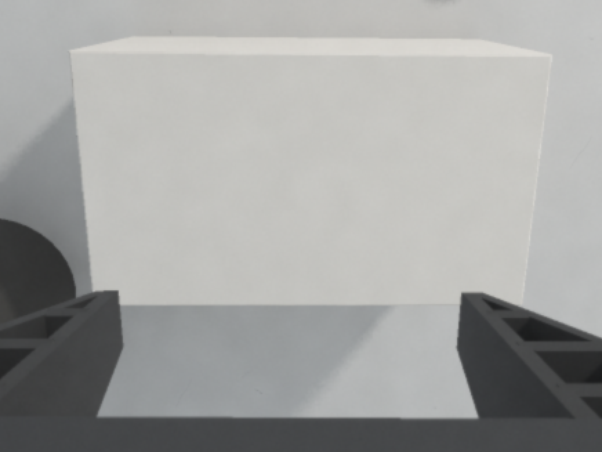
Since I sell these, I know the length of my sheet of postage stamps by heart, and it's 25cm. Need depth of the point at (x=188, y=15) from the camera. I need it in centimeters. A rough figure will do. 32cm.
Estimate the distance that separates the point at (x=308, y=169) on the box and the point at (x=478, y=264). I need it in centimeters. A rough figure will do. 8cm.
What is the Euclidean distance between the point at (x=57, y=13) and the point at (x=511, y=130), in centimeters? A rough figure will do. 23cm.
